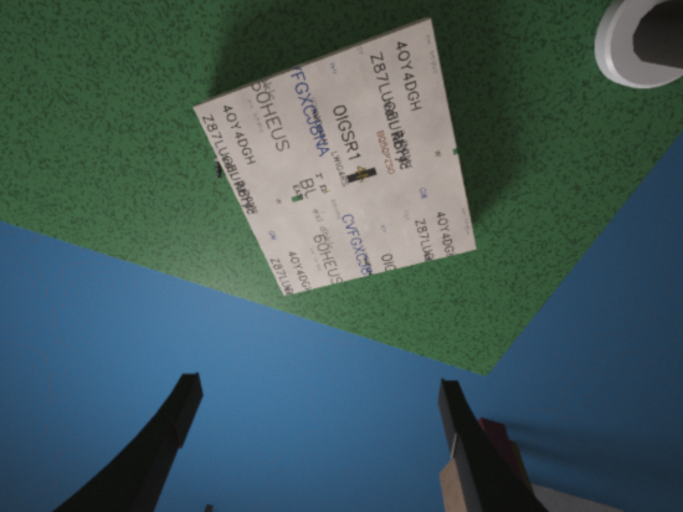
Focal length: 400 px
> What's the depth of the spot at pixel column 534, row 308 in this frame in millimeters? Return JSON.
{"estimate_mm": 518}
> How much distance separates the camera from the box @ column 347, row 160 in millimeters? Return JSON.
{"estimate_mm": 386}
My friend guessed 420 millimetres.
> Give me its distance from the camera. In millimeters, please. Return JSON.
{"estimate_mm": 386}
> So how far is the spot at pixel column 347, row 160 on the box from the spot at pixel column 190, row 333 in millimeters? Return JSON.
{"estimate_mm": 1568}
